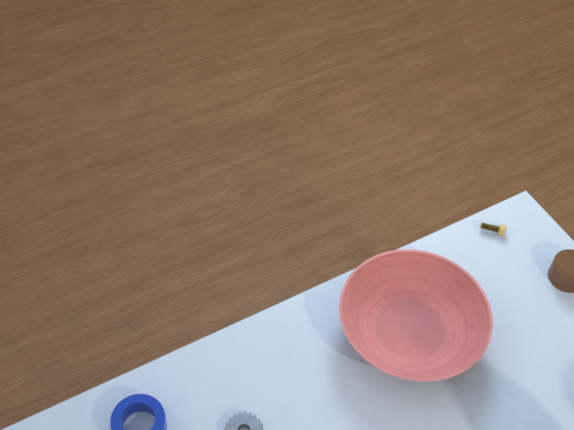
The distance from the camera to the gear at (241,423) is 74 centimeters.
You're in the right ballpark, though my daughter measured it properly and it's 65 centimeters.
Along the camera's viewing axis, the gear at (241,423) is 65 centimeters out.
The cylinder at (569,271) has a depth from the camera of 74 centimeters.
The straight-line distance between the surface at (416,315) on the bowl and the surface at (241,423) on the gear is 19 centimeters.
